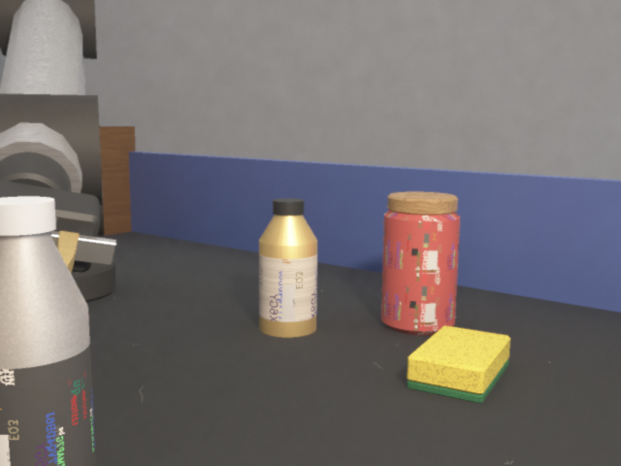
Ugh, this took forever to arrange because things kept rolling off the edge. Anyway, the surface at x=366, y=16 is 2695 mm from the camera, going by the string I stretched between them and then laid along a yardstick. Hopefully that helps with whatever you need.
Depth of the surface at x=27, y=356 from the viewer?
227 mm.

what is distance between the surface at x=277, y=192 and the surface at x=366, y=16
2083 mm.

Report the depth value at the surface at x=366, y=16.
2695 mm.

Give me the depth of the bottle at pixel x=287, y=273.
500 mm.

